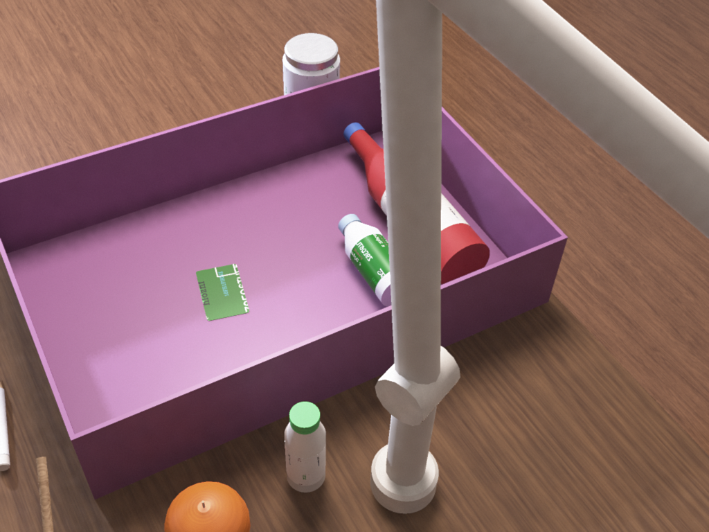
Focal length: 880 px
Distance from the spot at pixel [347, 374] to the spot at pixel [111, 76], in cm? approximately 197.9 centimetres
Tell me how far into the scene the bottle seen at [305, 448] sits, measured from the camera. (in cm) approximately 88 centimetres
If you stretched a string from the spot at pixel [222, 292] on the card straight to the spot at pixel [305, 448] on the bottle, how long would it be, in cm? approximately 31 centimetres
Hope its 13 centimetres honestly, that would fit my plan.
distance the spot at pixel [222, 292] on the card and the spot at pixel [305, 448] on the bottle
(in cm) approximately 31 centimetres
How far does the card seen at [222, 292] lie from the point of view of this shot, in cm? approximately 112.4 centimetres
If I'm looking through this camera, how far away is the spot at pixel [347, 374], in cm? approximately 101.2 centimetres
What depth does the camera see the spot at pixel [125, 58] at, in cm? approximately 277 centimetres
